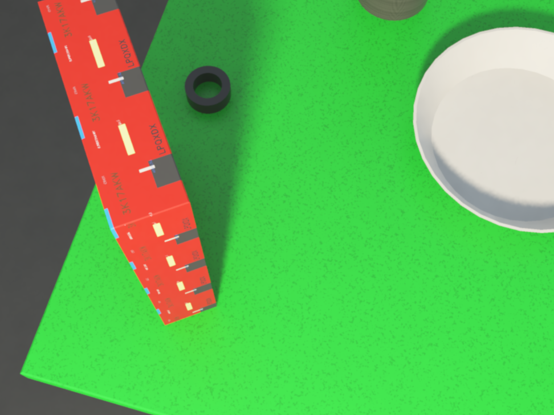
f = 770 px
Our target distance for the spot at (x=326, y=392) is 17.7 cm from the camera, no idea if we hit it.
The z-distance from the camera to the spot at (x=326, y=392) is 75.2 cm.
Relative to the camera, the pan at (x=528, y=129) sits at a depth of 85.3 cm.
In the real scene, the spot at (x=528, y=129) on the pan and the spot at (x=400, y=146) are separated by 14.2 cm, point to point.
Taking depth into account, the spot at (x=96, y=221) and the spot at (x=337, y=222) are 25.3 cm apart.
